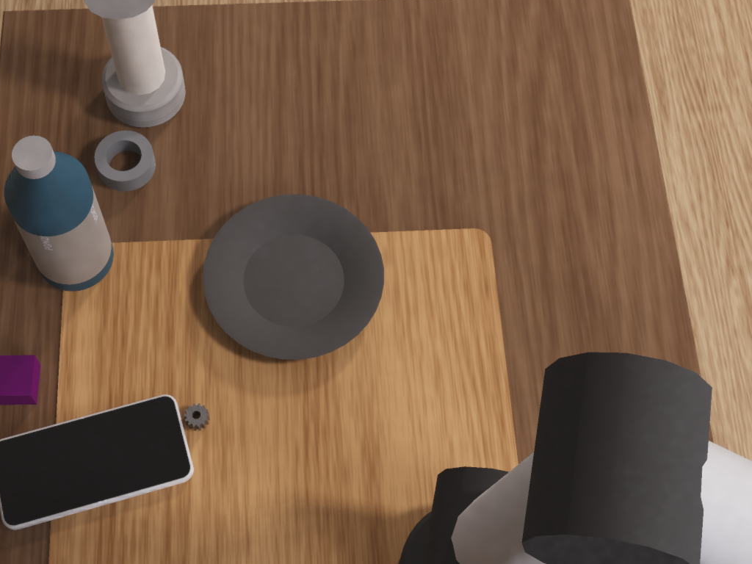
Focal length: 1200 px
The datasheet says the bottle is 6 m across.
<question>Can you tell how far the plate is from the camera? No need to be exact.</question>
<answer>104 centimetres.</answer>
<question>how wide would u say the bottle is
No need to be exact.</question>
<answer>I think there's been a mix-up: it looks like 6 centimetres, not 6 m.</answer>
